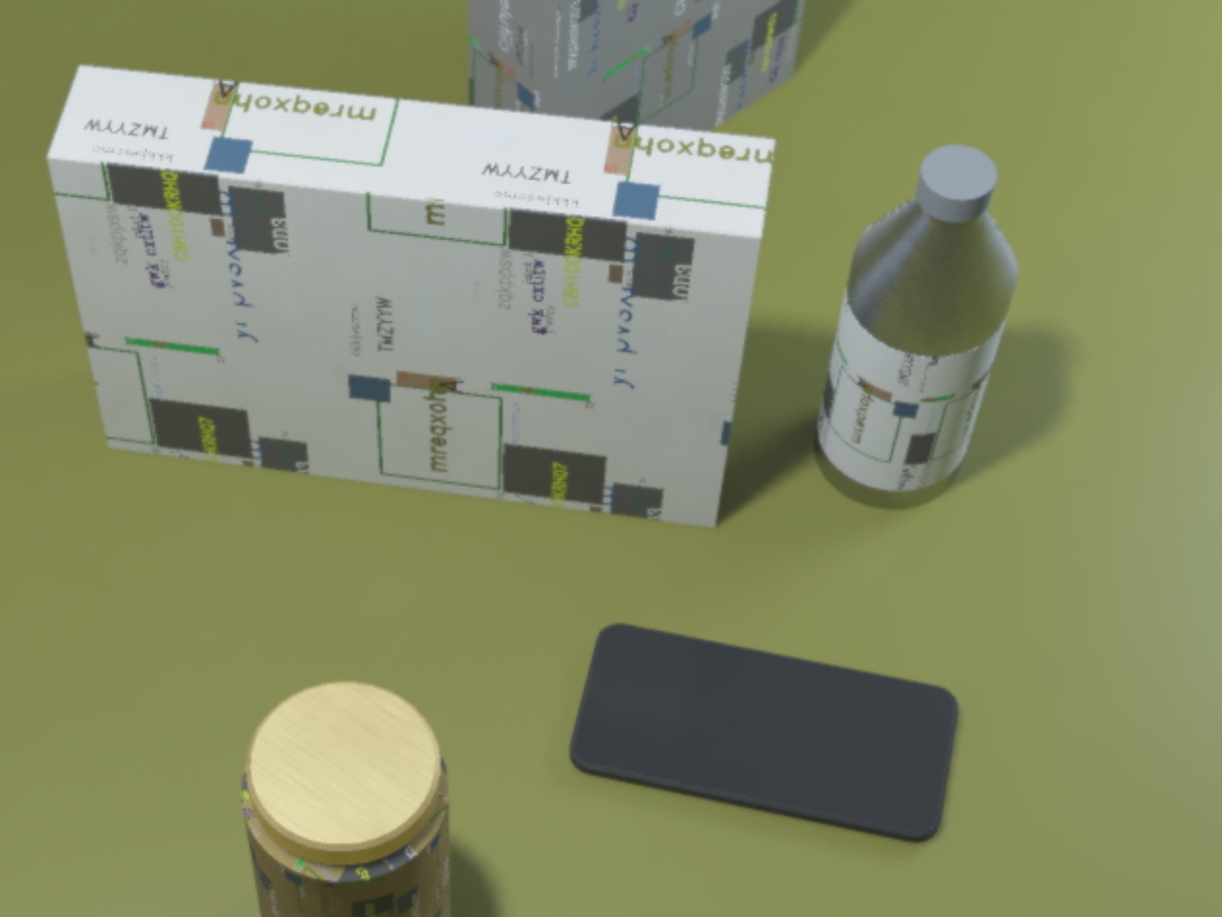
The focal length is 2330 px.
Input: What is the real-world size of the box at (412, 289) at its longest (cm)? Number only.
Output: 29.1
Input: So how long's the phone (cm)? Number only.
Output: 15.9
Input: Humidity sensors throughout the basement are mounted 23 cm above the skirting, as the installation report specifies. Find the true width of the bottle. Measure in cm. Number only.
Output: 6.7
